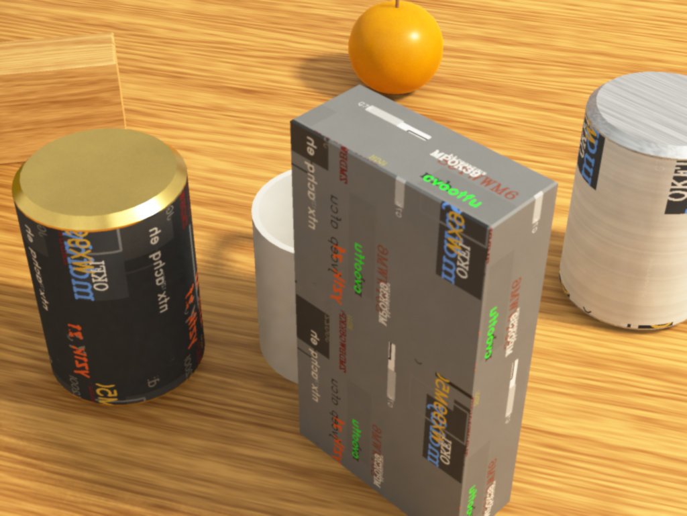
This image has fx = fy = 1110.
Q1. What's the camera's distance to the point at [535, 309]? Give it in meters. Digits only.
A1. 0.401

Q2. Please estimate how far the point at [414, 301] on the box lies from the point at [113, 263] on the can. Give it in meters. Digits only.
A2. 0.137

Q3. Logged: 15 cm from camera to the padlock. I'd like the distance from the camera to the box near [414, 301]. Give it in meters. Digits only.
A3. 0.393

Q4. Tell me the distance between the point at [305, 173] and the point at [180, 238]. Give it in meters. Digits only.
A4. 0.094

